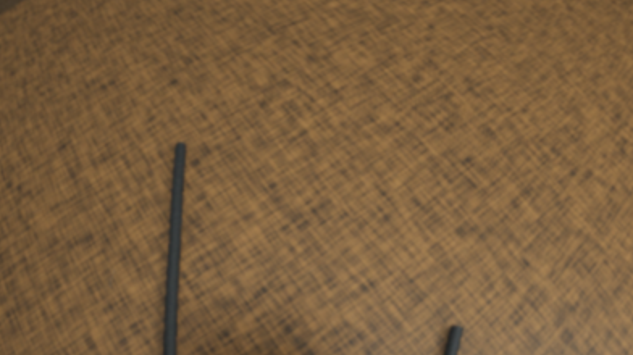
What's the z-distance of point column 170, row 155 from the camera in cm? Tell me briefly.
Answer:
Roughly 22.9 cm from the viewpoint.
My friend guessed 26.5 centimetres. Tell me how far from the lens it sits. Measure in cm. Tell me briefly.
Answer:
Roughly 22.9 cm.
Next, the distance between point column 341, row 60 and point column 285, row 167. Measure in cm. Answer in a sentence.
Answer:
That's roughly 8.3 cm.
